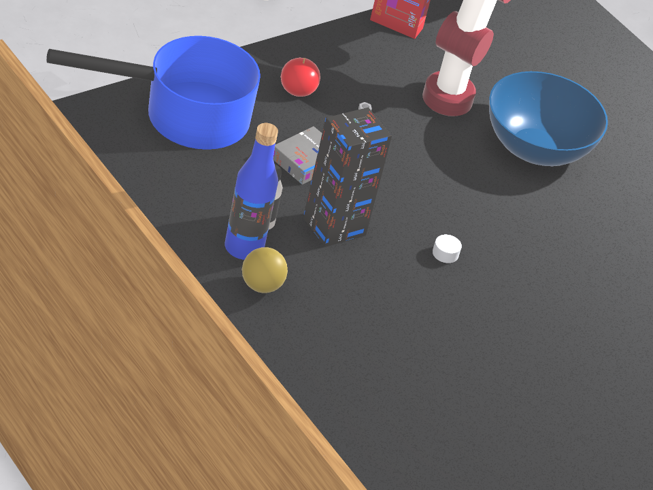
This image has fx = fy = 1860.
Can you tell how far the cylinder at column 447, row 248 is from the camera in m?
2.84 m

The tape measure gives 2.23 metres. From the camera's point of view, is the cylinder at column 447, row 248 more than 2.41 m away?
no

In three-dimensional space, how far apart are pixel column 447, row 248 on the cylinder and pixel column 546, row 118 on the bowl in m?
0.32 m

